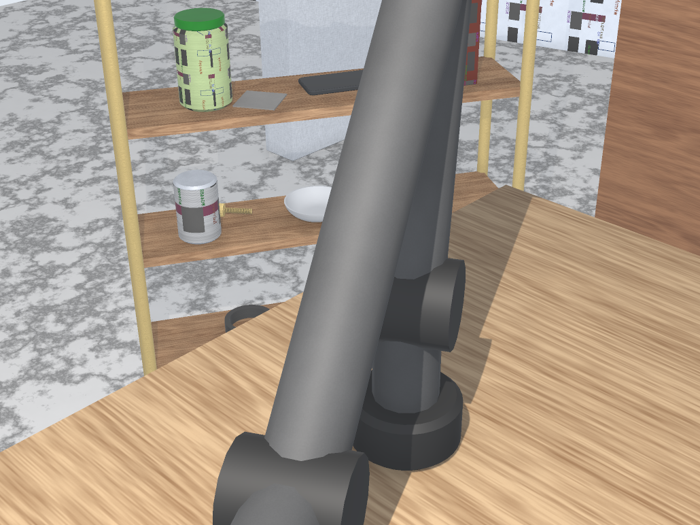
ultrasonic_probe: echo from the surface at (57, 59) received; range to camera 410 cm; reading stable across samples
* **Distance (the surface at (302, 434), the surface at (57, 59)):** 392.4 cm.
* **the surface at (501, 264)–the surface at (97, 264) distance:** 200.4 cm.
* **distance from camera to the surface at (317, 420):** 46 cm.
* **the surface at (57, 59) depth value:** 410 cm.
